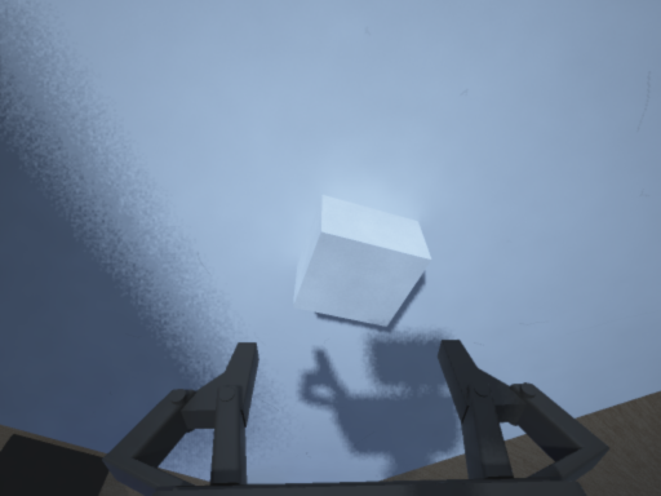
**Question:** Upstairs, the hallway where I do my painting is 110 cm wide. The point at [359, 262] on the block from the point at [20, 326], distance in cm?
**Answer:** 23.9 cm

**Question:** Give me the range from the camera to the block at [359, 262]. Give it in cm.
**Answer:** 15.3 cm

